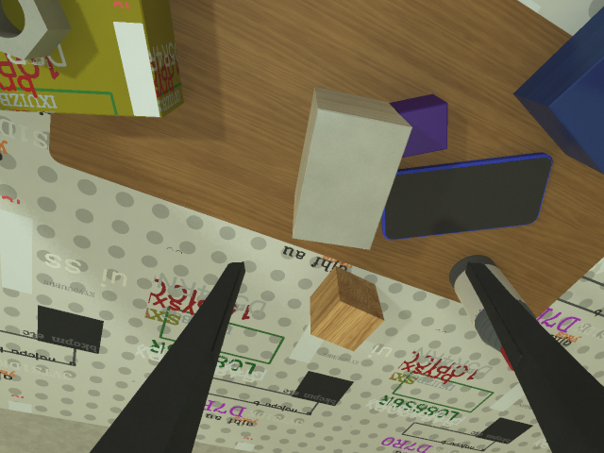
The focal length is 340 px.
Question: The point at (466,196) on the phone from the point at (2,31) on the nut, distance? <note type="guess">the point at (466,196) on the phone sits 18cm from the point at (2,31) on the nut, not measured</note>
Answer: 32.2cm.

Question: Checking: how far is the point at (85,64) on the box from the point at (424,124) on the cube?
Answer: 21.2cm.

